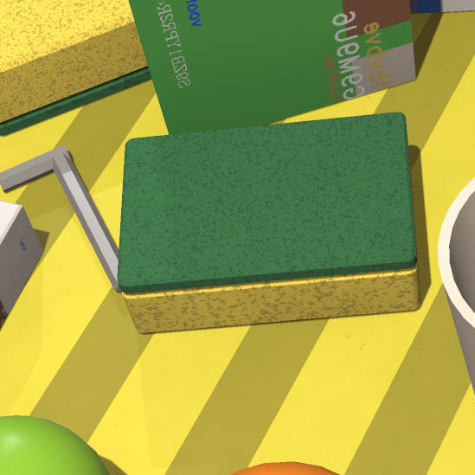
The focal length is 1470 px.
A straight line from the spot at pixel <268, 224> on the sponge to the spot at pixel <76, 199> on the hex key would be 3 in long.
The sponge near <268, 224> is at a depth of 19 in.
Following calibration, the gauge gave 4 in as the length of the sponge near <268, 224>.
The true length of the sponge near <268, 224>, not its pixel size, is 4 in.
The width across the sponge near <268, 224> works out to 3 in.
